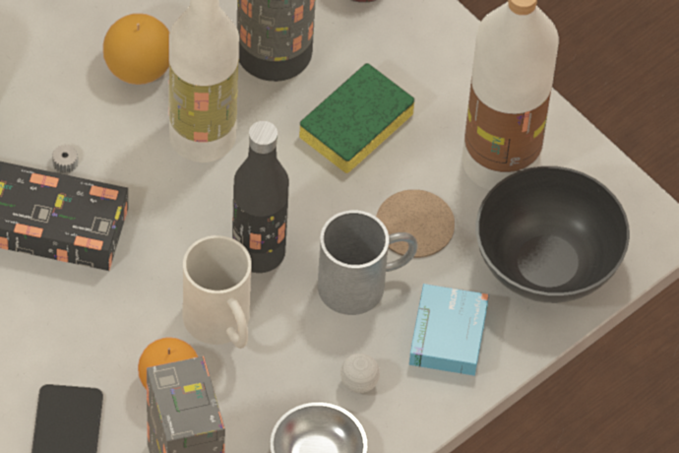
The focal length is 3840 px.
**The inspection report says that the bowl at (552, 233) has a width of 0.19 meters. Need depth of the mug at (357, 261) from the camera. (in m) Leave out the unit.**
5.05

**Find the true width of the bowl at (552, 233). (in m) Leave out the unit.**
0.19

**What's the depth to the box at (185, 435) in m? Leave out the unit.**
4.7

